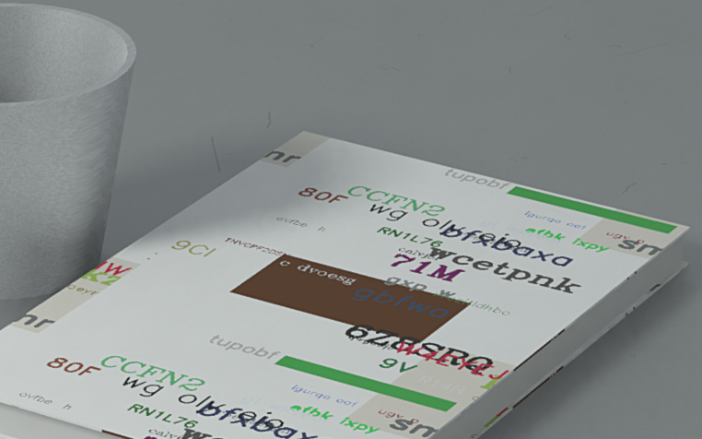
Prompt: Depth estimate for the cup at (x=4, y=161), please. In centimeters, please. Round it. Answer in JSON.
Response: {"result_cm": 142}

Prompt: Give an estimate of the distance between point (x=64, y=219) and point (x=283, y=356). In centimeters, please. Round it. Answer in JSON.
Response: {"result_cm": 11}

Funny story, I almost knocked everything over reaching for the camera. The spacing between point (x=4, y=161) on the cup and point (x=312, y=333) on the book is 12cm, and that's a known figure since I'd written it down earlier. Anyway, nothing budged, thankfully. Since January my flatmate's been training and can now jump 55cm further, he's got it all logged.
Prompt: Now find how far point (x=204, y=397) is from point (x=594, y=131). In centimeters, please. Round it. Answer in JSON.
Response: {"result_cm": 28}

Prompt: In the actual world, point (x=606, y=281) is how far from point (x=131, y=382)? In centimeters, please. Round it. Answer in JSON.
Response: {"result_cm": 17}

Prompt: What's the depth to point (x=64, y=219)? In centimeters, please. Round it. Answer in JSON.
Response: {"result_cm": 143}

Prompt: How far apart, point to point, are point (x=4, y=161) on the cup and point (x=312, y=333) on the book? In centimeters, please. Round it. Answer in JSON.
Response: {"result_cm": 12}

